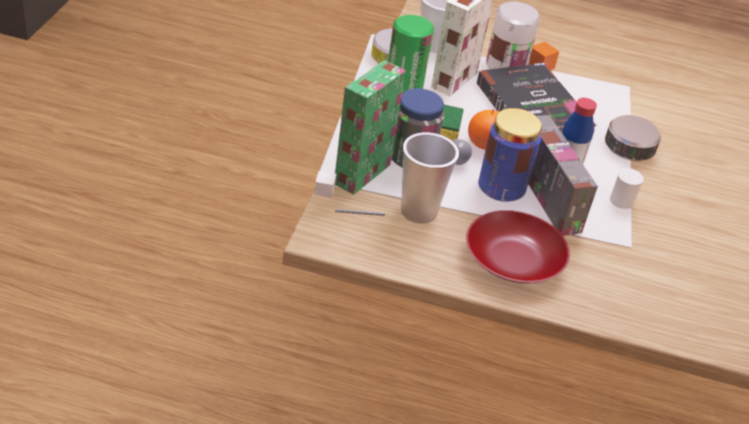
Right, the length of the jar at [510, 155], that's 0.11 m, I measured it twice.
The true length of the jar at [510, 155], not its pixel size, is 0.11 m.
